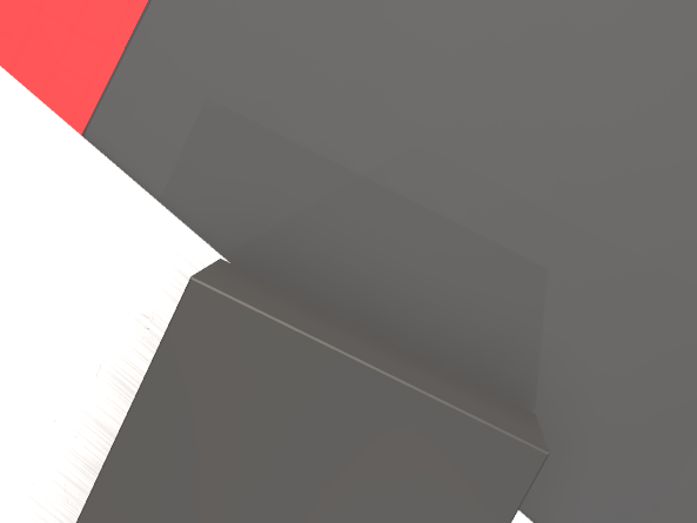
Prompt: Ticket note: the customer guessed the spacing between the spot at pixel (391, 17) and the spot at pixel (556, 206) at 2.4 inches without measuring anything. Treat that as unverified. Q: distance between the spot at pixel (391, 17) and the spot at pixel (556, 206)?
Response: 4.3 inches

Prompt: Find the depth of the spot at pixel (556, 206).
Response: 15.1 inches

